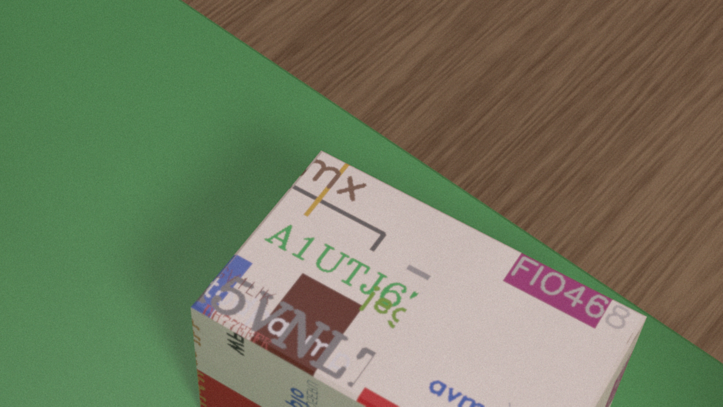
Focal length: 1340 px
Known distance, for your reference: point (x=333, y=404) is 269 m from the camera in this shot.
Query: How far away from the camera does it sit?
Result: 269 m can't be right. It looks like about 269 millimetres.
